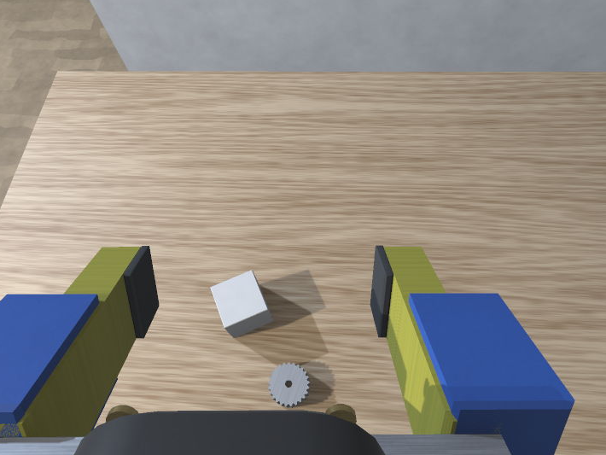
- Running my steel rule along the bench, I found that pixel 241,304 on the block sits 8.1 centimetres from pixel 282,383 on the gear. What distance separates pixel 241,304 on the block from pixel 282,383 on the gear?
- 8.1 centimetres
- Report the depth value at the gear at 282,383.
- 40.1 centimetres
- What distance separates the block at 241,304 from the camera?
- 41.2 centimetres
